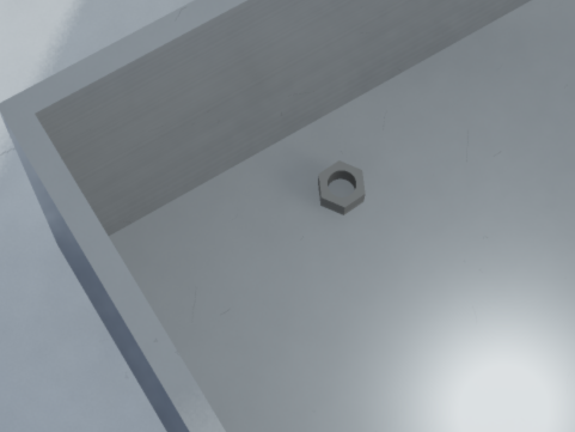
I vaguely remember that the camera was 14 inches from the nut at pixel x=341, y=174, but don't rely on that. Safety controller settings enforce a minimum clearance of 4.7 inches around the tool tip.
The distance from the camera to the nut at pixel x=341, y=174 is 19.8 inches.
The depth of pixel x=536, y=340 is 19.2 inches.
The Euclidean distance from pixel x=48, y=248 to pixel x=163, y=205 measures 1.8 inches.
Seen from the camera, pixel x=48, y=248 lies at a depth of 19.7 inches.
